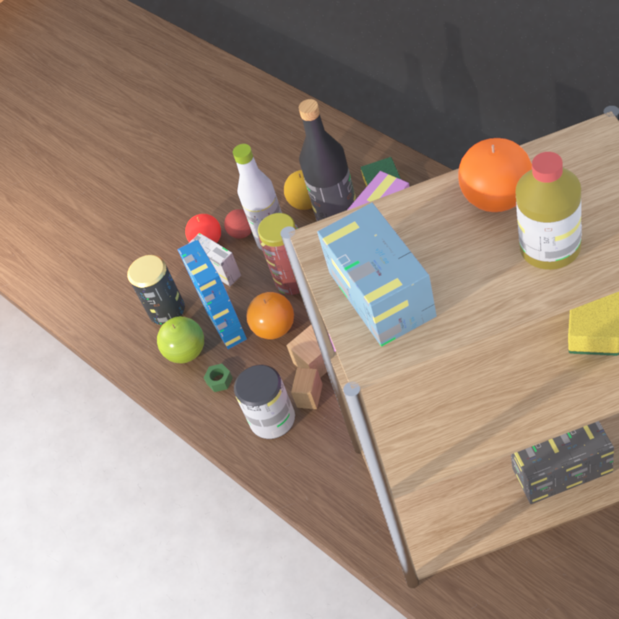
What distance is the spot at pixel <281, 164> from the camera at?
Approximately 213.6 cm

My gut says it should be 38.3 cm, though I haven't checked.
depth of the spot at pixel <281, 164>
Approximately 213.6 cm

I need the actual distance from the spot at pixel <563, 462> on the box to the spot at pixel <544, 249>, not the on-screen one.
Approximately 48.5 cm

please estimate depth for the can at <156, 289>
Approximately 188.5 cm

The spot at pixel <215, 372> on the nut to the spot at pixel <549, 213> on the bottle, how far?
Approximately 85.2 cm

